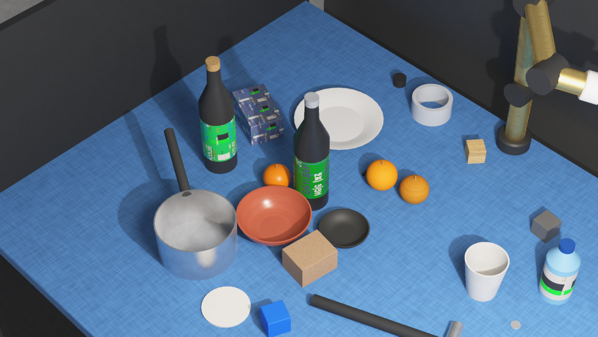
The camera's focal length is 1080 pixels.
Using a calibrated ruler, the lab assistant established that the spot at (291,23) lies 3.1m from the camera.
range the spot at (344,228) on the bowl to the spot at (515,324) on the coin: 0.5m
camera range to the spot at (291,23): 3.1m
